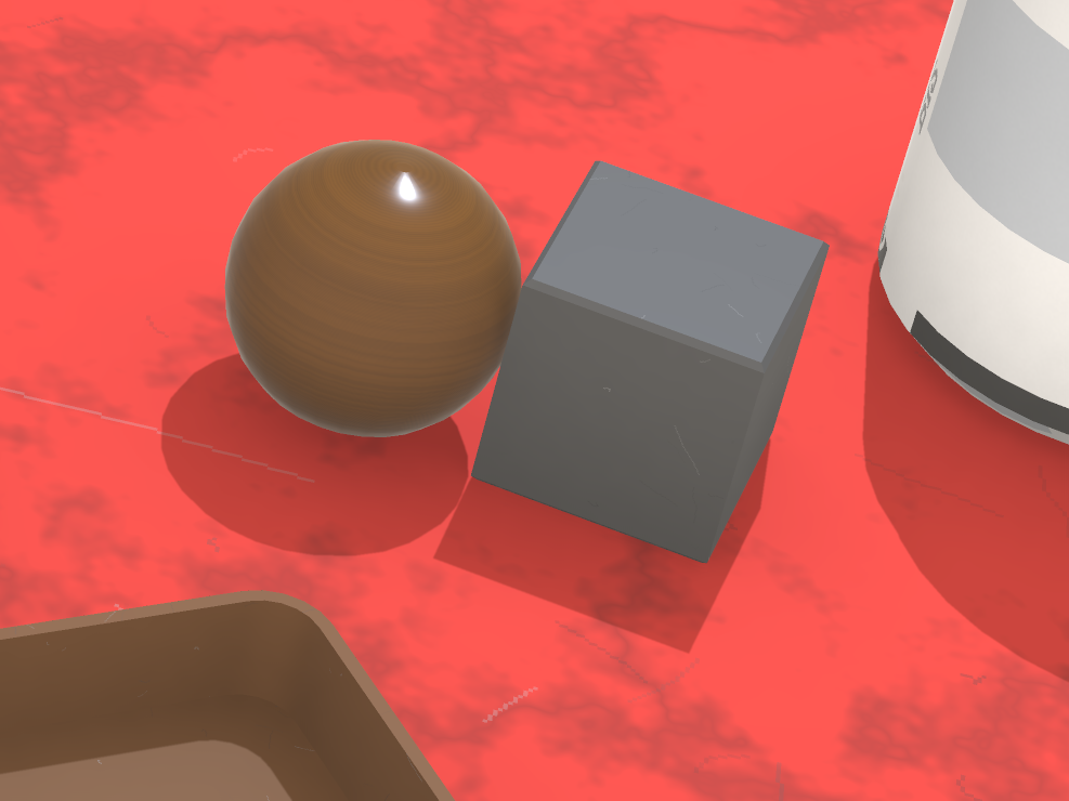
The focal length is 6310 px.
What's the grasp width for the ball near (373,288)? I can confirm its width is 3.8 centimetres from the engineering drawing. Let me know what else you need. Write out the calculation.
True size = 3.8 cm (your figure)
No estimate is needed, so the answer is 3.8 cm.
